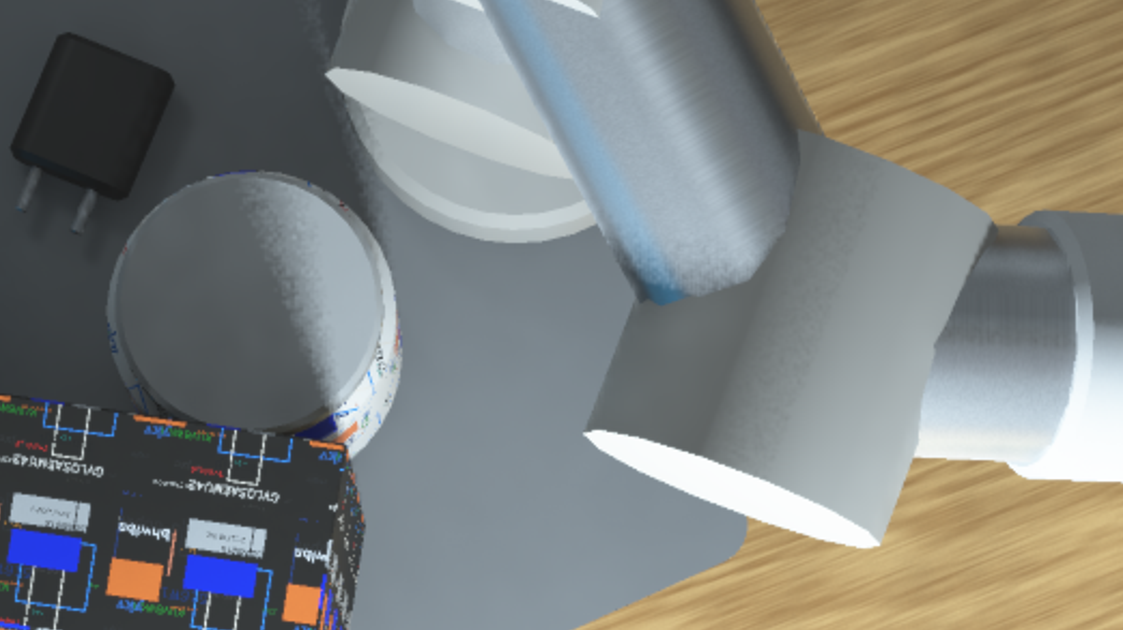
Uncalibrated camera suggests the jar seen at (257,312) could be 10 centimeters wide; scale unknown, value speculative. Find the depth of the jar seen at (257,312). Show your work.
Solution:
True span ~ 8.9 cm
Edges: (114, 273), (399, 332)
Apparent span = sqrt((399 - 114)**2 + (332 - 273)**2) = 291 px
Focal length ~ 7110 px
Distance from the camera = focal length * true span / apparent span = 7110 * 8.9 / 291 = 217.5 cm
